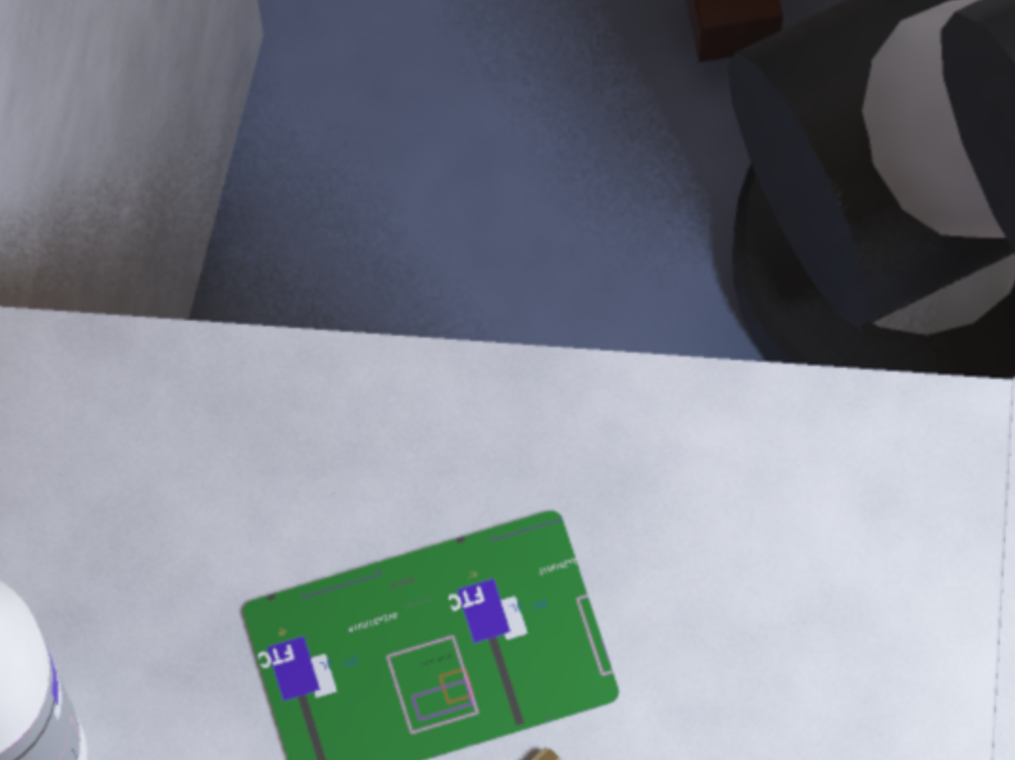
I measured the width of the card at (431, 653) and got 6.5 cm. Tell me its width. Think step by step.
Physical size = 6.5 cm (your figure)
There's nothing to calculate: the width is 6.5 cm.
